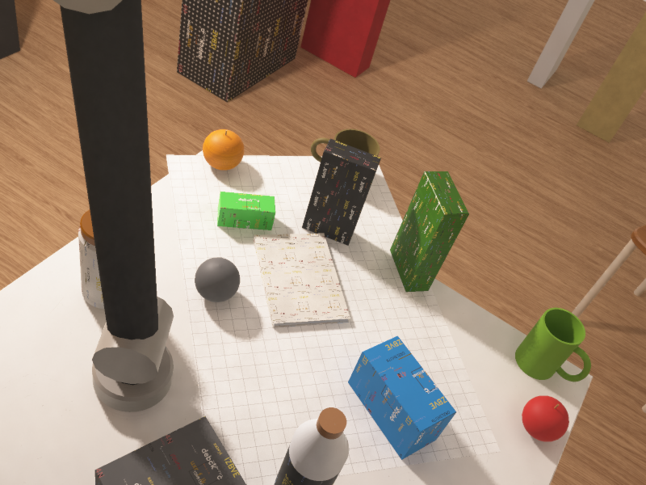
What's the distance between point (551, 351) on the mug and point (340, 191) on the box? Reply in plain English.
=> approx 40.1 centimeters
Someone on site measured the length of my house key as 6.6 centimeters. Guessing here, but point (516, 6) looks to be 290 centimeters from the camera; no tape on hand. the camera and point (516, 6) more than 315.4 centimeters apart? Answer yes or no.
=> yes
